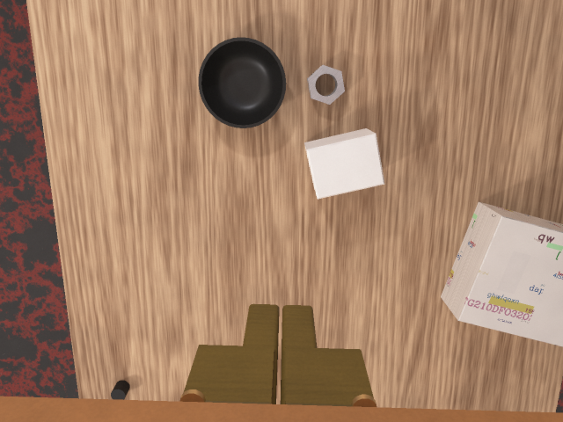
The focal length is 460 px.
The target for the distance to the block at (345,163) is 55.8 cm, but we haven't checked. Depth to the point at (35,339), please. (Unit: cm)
130.6 cm.
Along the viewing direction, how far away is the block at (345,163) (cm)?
41.3 cm.
